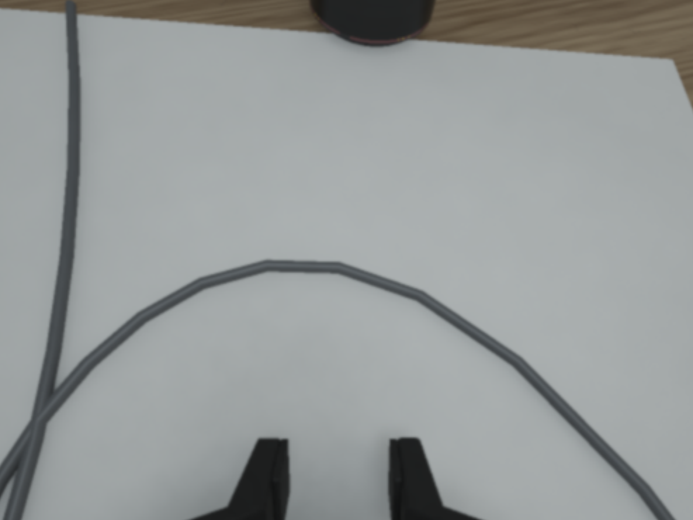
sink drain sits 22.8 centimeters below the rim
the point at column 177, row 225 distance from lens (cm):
16.6
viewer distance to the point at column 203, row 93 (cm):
19.6
